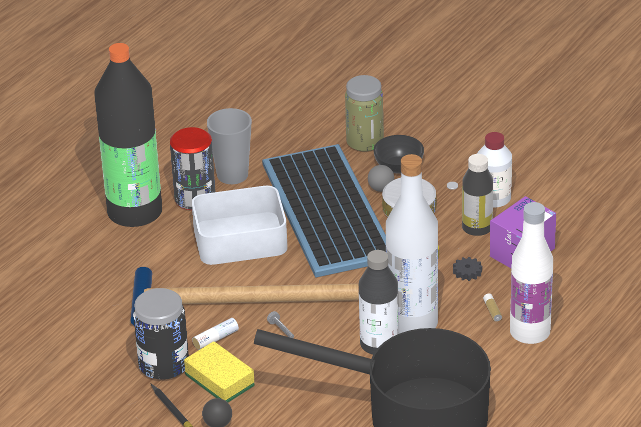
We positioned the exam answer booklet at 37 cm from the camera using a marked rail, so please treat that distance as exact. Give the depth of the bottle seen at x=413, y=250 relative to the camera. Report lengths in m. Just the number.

3.43

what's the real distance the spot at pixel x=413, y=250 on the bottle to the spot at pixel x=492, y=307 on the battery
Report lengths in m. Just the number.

0.2

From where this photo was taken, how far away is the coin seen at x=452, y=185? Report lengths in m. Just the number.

3.82

